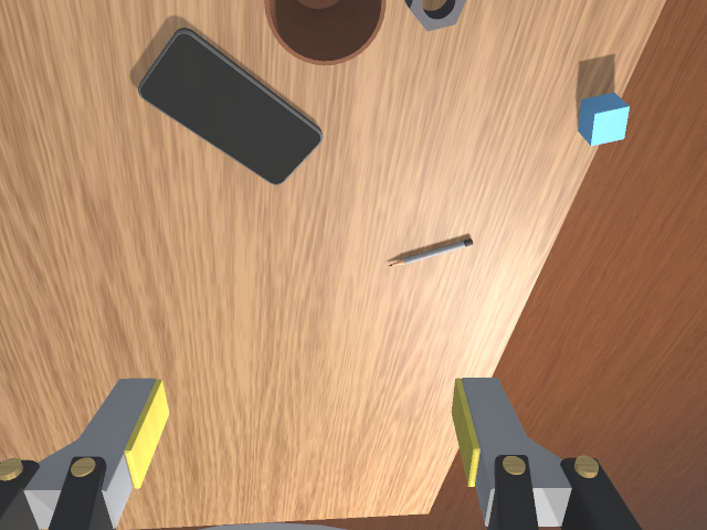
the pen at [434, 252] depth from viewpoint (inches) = 23.5
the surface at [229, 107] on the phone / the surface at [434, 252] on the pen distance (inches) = 10.2
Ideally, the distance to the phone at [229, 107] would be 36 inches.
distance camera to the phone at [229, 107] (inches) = 18.2
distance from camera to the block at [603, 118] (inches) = 19.2
